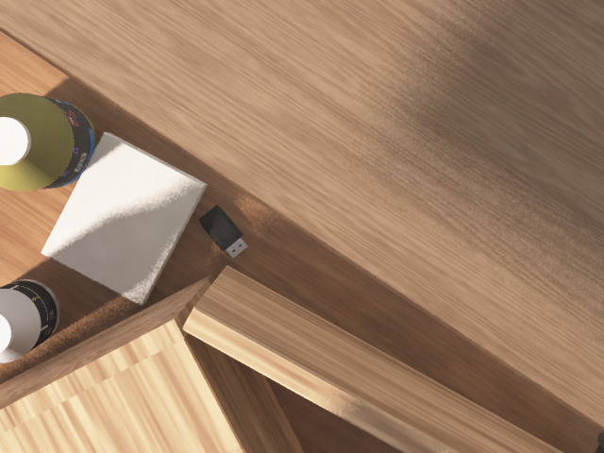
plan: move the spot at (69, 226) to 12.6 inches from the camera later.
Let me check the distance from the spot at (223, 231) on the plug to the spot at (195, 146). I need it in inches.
about 32.2 inches

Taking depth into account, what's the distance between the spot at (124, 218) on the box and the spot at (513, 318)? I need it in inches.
about 36.8 inches

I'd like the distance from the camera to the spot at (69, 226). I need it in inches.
about 48.5 inches

